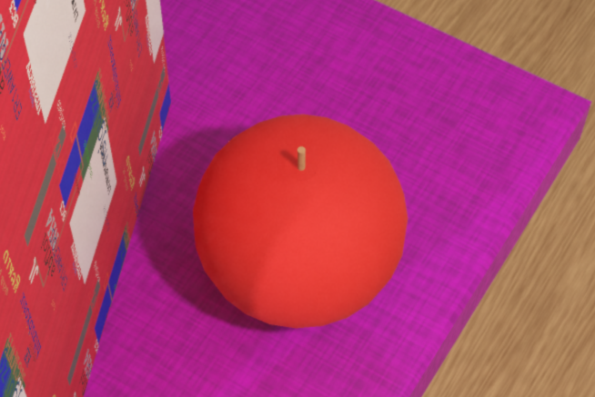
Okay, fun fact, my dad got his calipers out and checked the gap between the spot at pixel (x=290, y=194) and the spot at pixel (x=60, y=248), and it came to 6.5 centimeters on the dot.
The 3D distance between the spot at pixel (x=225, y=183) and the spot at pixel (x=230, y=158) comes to 0.8 centimeters.
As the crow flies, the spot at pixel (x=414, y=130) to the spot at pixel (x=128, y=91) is 10.6 centimeters.
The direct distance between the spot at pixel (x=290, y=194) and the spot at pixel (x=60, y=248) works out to 6.5 centimeters.
